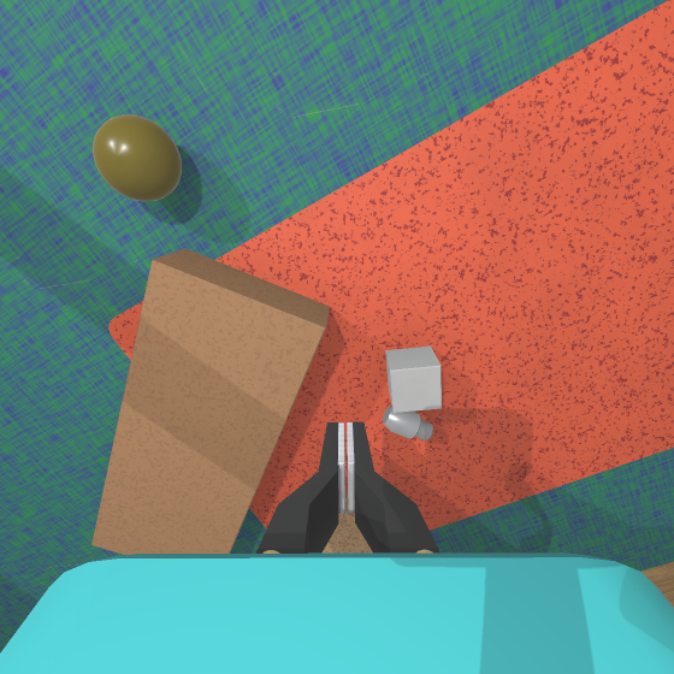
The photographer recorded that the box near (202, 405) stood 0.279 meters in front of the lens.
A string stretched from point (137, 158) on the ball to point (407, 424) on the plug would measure 0.278 meters.
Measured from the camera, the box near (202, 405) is 0.279 meters away.
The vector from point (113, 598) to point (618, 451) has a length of 0.42 meters.
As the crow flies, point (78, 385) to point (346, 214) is 0.294 meters.
